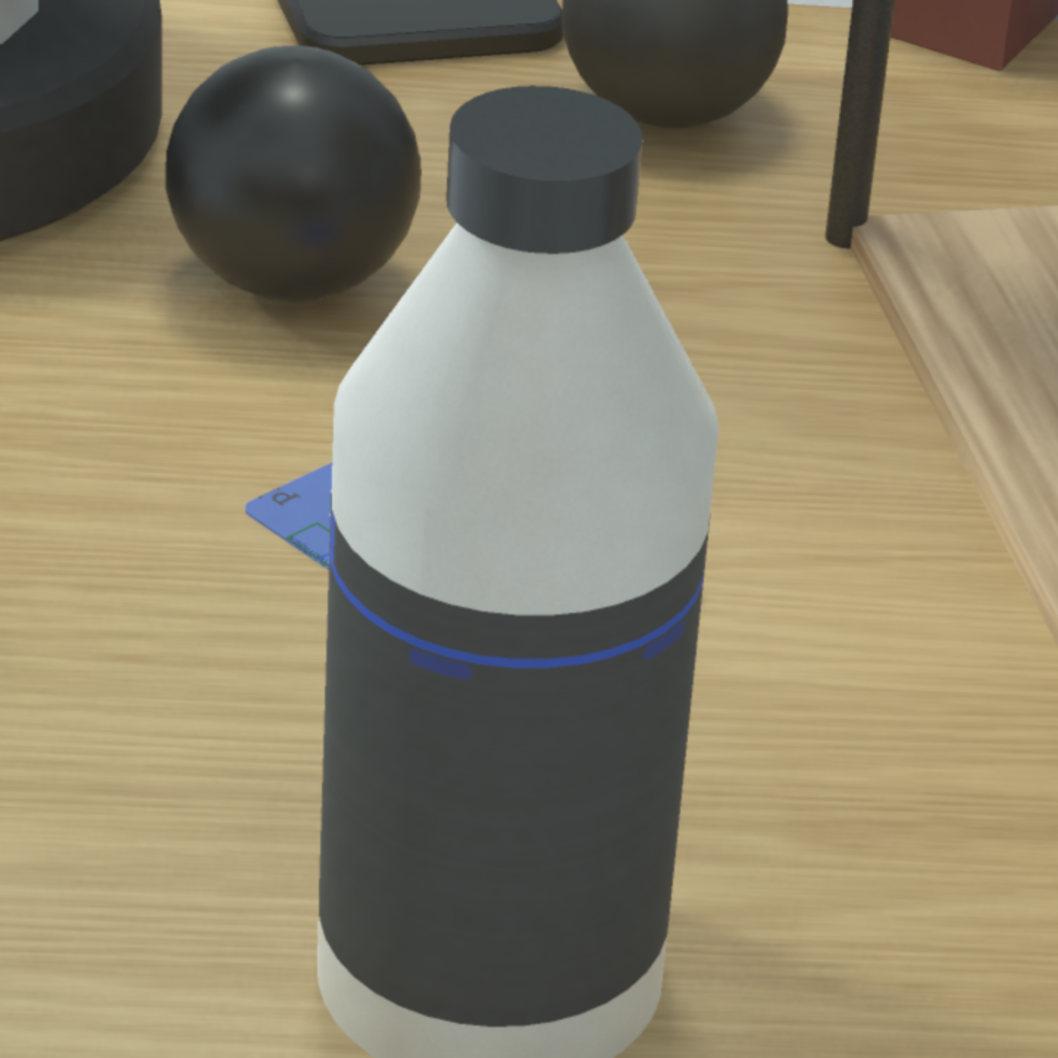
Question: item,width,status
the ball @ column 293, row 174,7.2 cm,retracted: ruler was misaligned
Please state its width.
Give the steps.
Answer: Distance ~ 83.2 cm
Opposite edges: (166, 173), (420, 173)
Size in the image = 420 - 166 = 254 px
Focal length ~ 3710 px
True size = distance * size in the image / focal length = 83.2 * 254 / 3710 = 5.7 cm
